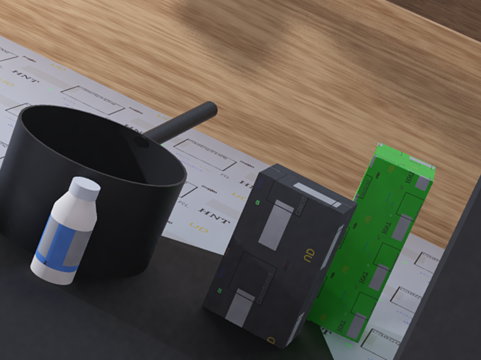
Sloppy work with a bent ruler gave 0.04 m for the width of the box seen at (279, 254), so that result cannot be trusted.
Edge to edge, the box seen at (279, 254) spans 0.11 m.
